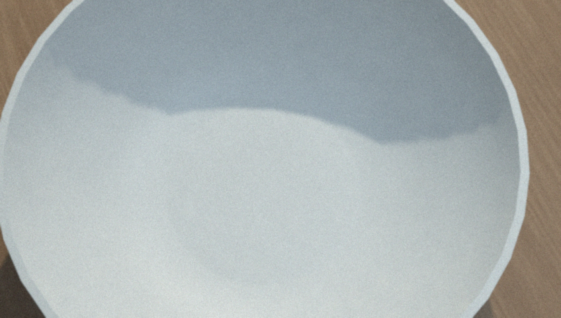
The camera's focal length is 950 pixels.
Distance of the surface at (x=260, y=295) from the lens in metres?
0.347m.
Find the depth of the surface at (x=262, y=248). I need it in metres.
0.355m.
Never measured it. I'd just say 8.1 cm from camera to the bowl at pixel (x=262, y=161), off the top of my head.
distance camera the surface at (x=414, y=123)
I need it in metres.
0.366m.
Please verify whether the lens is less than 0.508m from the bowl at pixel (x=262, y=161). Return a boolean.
True
